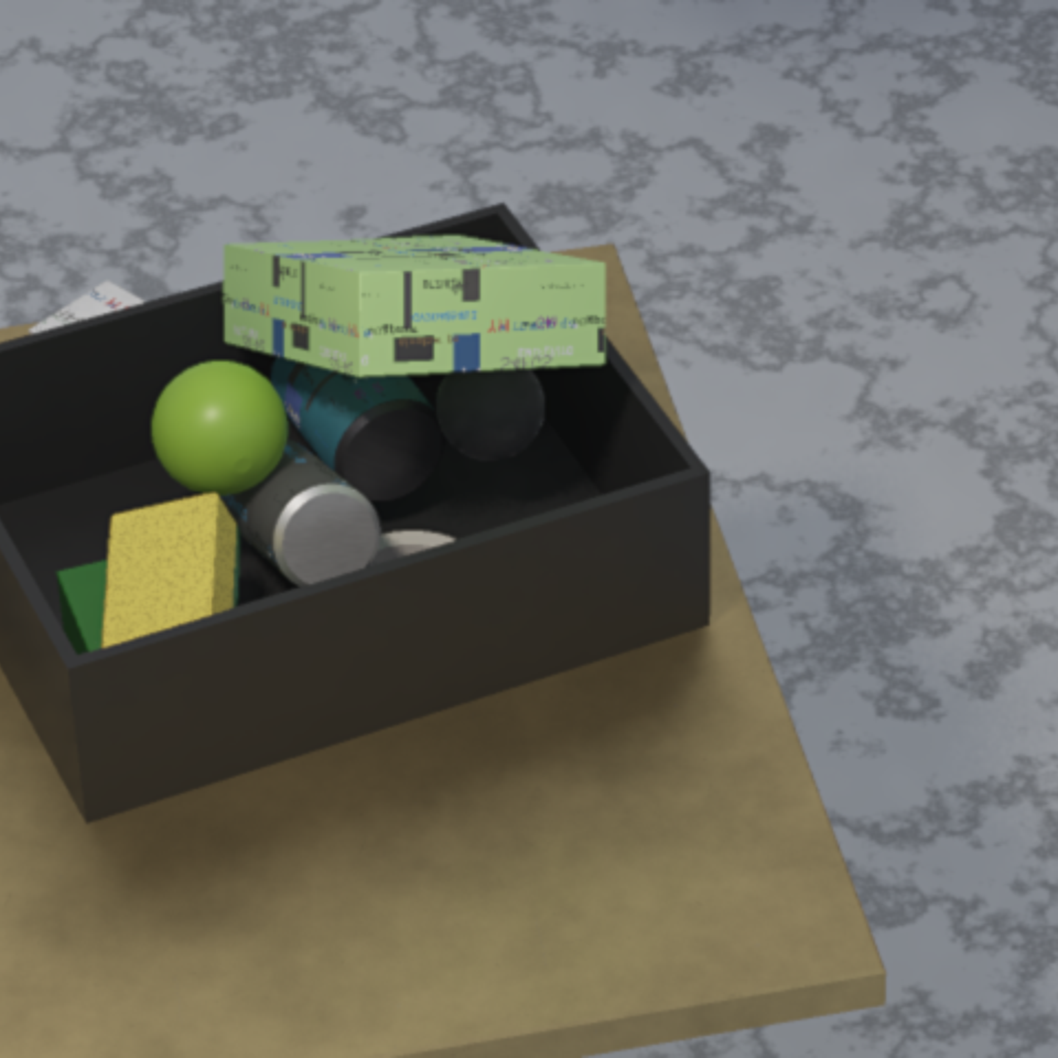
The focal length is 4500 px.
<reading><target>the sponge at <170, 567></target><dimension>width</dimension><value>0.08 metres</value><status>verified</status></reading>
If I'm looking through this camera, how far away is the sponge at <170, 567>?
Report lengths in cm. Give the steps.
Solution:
Actual span = 8.0 cm (as stated)
Endpoints: (106, 581), (239, 552)
Apparent span = √((239 − 106)² + (581 − 552)²) = 136 px
Distance = focal length × actual span ÷ apparent span = 4500 × 8.0 ÷ 136 = 264.7 cm
